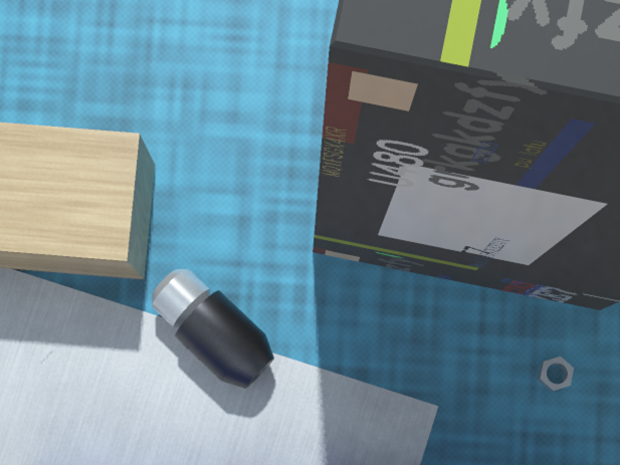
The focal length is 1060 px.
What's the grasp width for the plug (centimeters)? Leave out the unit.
1.9
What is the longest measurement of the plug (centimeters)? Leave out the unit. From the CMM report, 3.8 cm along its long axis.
3.8
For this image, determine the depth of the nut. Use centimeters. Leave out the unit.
30.8
